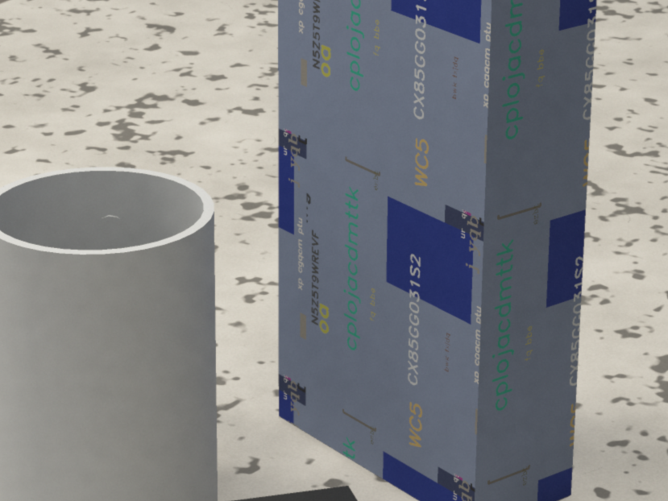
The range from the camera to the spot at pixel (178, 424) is 27 inches.
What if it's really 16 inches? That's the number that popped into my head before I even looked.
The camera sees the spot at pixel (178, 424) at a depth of 27 inches.
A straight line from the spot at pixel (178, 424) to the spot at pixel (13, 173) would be 12 inches long.
